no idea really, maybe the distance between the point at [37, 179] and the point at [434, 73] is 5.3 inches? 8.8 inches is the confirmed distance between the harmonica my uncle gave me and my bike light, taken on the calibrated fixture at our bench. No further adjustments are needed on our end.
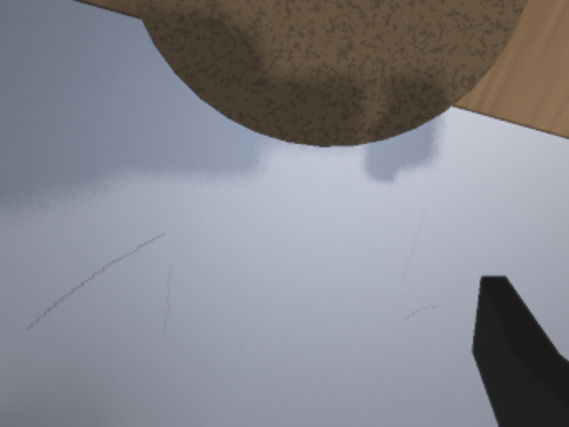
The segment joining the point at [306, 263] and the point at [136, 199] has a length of 1.8 inches.
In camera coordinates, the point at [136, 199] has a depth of 7 inches.
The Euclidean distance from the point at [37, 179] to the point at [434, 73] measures 4 inches.
